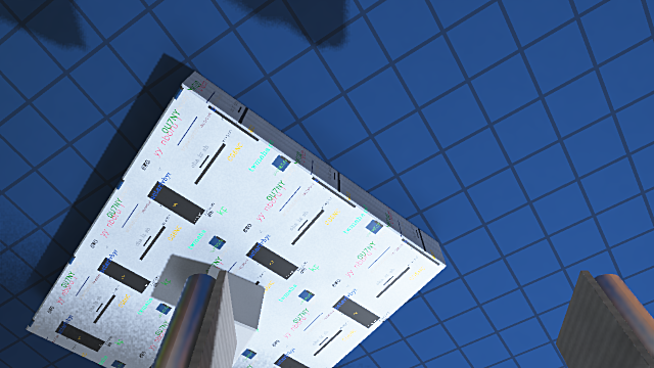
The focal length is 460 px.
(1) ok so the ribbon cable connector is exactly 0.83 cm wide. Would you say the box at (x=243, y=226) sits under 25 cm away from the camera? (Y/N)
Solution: Y
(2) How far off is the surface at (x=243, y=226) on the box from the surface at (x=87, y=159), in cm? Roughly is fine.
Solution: 8 cm
